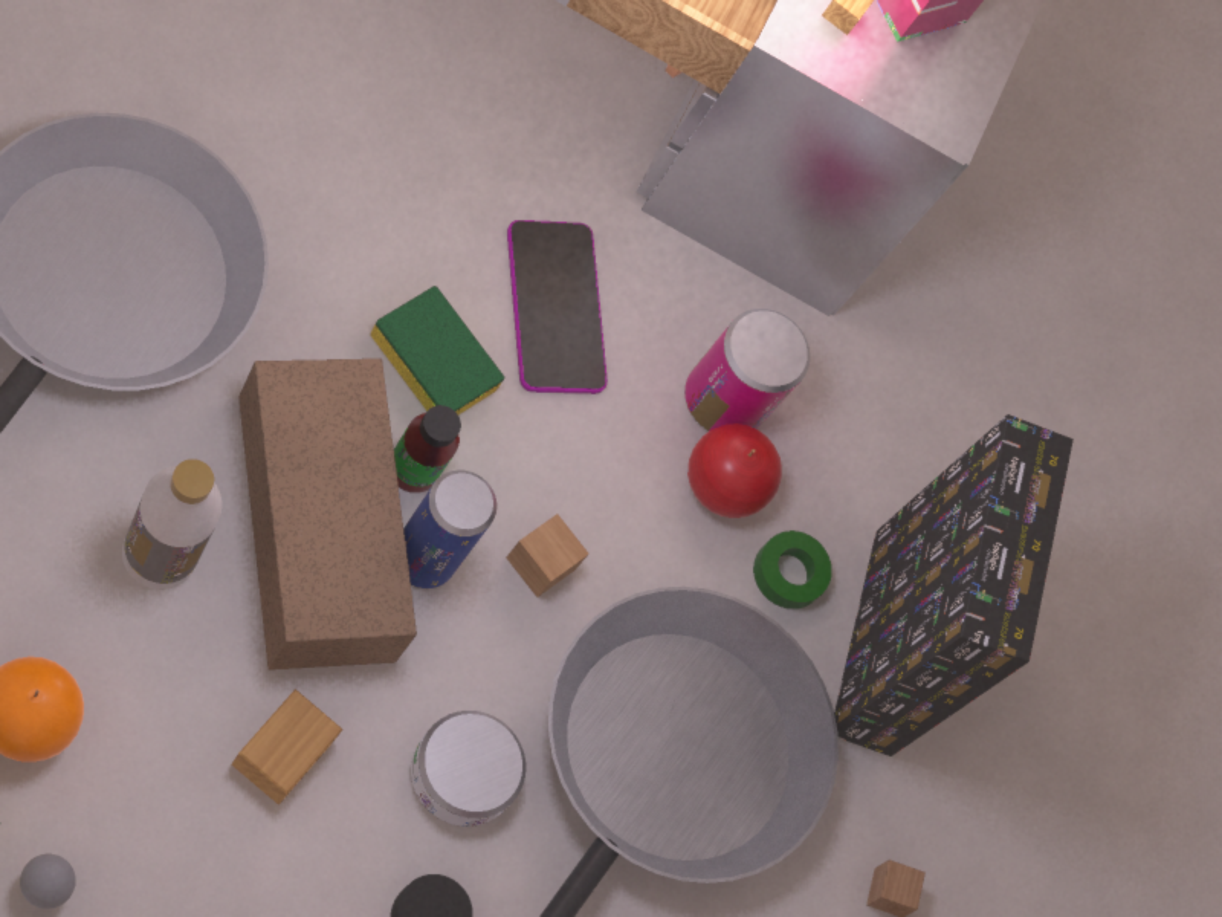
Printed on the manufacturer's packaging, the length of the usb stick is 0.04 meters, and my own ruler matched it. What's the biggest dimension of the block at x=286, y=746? 0.07 meters
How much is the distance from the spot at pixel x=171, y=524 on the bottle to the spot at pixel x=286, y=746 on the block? 0.19 meters
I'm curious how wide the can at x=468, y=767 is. 0.09 meters
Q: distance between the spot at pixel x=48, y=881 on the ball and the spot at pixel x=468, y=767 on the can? 0.33 meters
